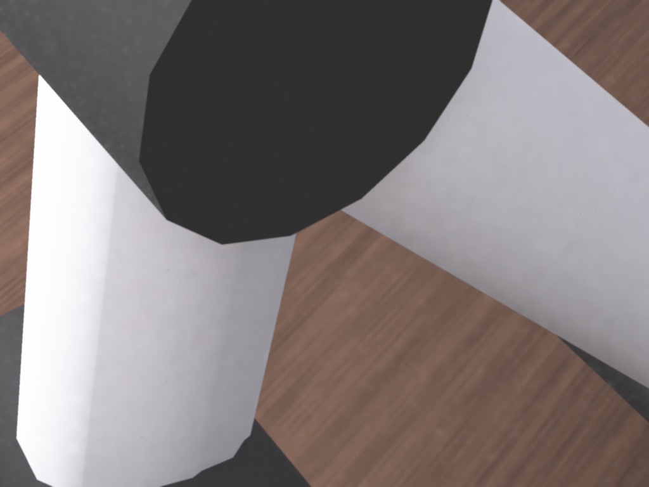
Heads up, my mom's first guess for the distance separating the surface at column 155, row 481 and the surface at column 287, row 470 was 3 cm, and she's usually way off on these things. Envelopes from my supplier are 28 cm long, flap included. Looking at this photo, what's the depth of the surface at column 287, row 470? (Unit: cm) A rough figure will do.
46 cm
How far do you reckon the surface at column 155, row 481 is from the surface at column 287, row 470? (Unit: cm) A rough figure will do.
5 cm
